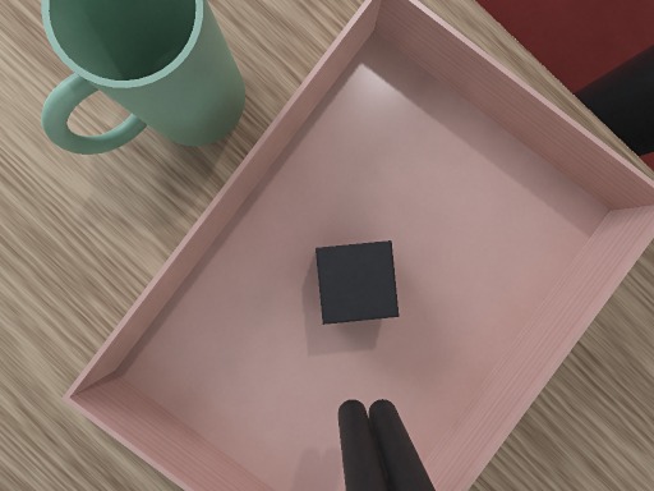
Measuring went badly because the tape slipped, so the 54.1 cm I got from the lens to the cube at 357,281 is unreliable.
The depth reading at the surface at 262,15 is 24.3 cm.
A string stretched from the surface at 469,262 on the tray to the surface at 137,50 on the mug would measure 24 cm.
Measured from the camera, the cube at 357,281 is 19.8 cm away.
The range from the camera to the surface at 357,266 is 19.8 cm.
